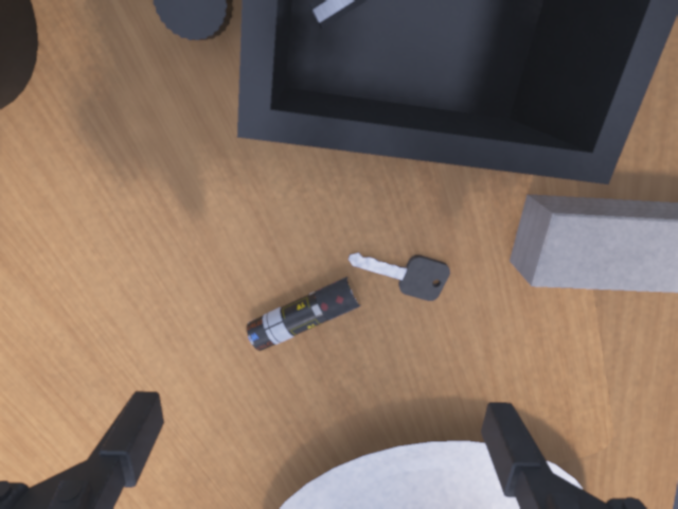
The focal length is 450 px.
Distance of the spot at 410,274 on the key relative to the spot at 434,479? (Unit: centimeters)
roughly 13.3 centimetres

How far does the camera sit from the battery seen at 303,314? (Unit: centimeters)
It's roughly 18.9 centimetres from the lens.

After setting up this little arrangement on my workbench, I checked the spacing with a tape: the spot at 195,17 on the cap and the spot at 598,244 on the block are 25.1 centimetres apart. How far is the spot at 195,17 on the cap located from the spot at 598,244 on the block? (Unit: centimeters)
Based on your figure, 25.1 centimetres.

